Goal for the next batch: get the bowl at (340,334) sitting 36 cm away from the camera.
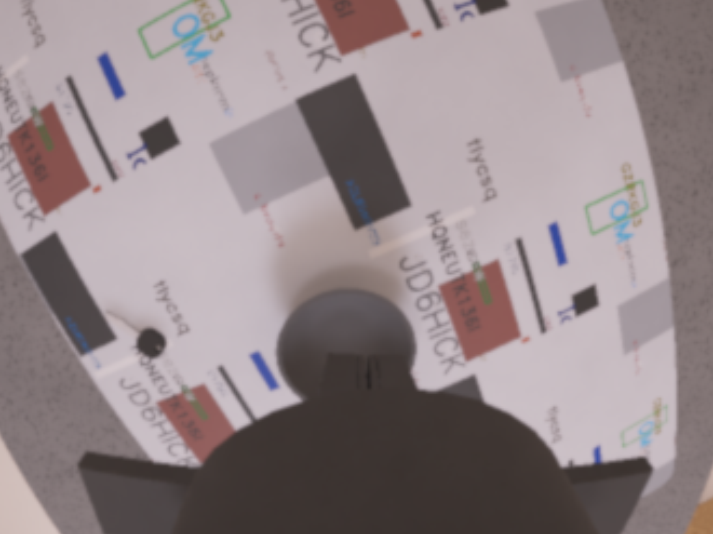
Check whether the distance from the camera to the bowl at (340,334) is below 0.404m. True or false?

True.

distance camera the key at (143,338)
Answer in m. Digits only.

0.258

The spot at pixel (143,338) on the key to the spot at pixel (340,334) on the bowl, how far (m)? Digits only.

0.118

